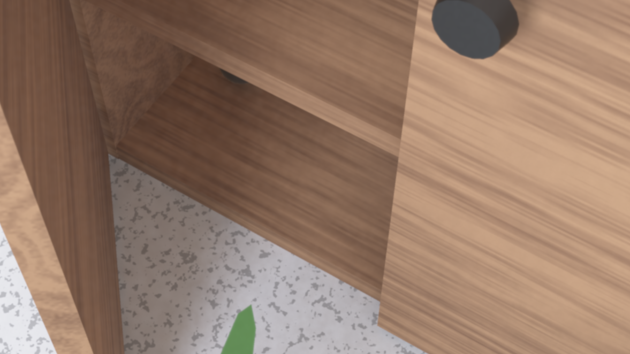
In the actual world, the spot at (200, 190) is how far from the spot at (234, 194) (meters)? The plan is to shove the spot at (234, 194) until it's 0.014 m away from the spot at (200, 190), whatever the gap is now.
0.02 m
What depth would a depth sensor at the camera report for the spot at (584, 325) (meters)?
0.482 m
